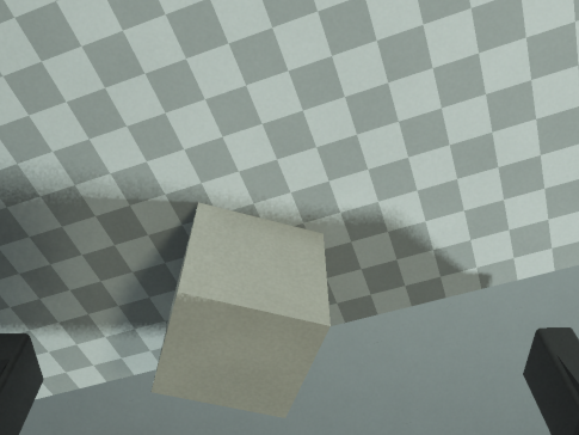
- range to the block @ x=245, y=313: 0.105 m.
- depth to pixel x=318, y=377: 1.281 m.
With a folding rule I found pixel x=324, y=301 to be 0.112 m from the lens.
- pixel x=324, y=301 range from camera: 0.112 m.
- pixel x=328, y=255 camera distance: 0.134 m.
